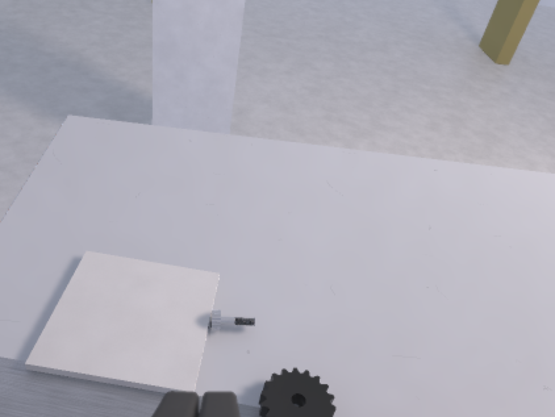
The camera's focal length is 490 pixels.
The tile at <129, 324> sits 0.32 m from the camera.
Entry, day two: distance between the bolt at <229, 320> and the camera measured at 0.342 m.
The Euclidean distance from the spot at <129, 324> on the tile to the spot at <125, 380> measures 0.044 m.
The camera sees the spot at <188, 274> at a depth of 0.375 m.
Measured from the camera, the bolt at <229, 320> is 0.342 m away.
